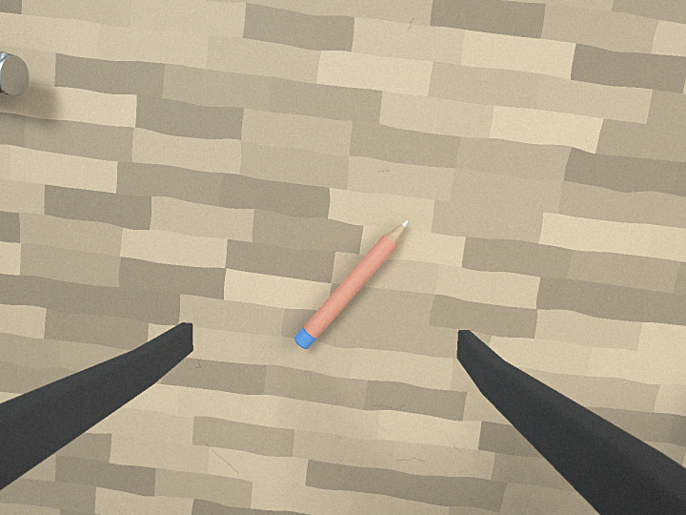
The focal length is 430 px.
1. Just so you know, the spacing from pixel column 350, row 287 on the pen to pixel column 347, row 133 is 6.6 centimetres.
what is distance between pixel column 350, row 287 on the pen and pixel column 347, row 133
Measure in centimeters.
6.6 centimetres
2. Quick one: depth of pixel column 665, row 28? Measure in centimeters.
approx. 17.7 centimetres
